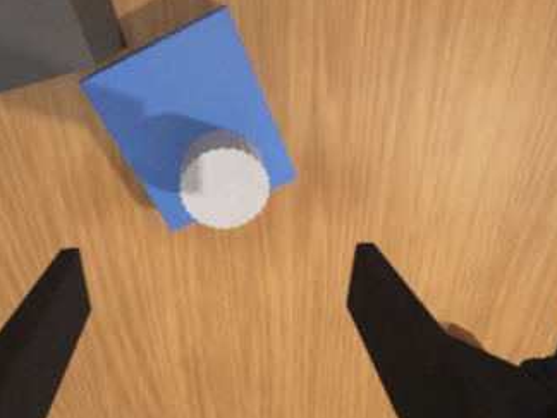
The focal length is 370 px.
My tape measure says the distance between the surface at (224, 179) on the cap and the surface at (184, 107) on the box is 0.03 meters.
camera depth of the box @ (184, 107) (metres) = 0.12
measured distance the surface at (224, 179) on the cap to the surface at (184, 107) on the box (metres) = 0.03
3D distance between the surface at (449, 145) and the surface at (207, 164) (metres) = 0.11
